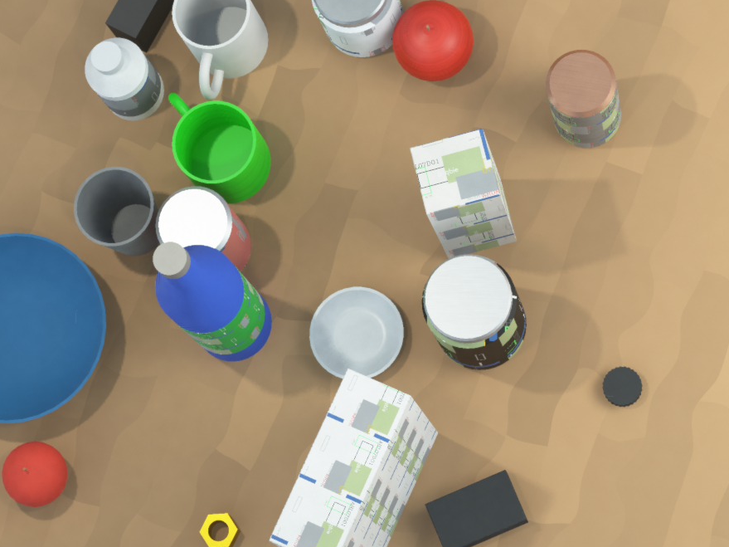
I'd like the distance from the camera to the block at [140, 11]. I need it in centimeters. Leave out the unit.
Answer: 261
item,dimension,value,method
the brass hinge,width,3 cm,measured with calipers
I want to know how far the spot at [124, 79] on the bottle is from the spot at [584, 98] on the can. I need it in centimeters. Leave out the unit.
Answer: 45
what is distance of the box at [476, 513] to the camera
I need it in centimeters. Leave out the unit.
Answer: 248
